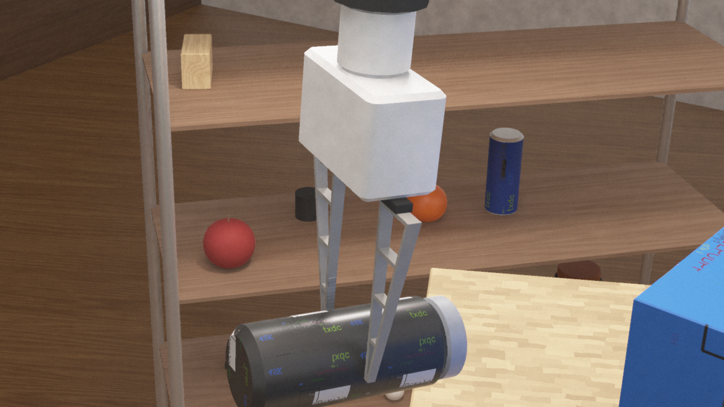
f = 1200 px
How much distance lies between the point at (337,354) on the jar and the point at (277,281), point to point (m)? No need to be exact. approx 0.97m
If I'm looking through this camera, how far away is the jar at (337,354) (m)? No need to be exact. About 0.74m.
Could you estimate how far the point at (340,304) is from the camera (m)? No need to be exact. It's roughly 2.68m from the lens.
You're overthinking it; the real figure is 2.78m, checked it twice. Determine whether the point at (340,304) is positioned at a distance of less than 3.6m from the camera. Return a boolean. true
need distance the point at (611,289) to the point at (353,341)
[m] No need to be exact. I get 0.6m.
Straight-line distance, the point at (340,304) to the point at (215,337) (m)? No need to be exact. It comes to 0.68m.
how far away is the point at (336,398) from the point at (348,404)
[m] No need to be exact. 1.19m
